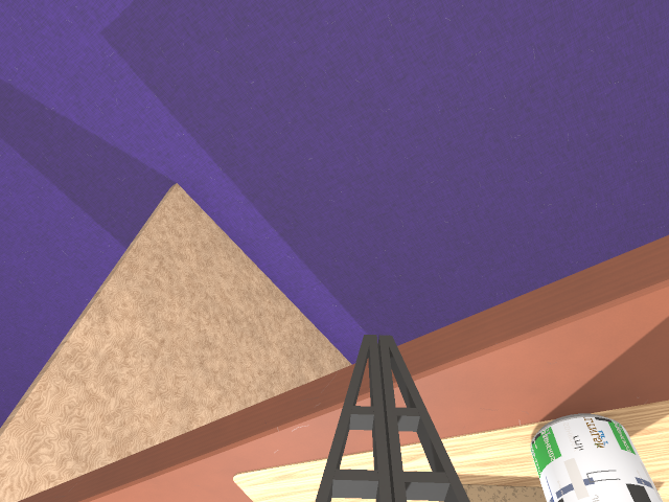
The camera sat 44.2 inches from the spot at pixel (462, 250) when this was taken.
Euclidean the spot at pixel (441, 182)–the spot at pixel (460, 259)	8.9 inches
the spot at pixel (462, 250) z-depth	44.2 inches
